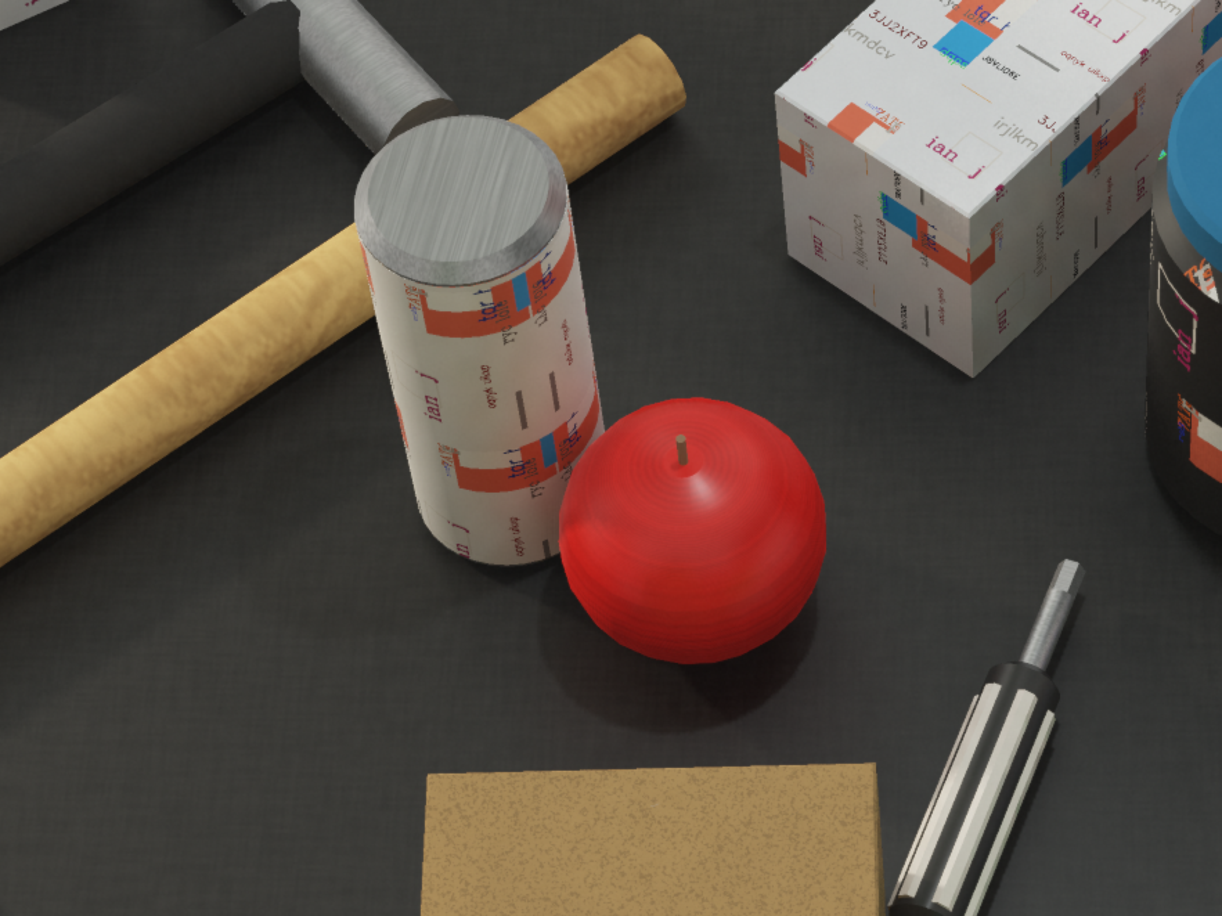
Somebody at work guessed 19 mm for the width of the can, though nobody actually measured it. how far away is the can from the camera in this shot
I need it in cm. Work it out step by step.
Physical span: about 5.2 cm
Edges: (386, 363), (587, 318)
Span in pixels = sqrt((587 - 386)^2 + (363 - 318)^2) = 206 px
Focal length: about 4220 px
Depth = focal length * physical span / span in pixels = 4220 * 5.2 / 206 = 106.5 cm
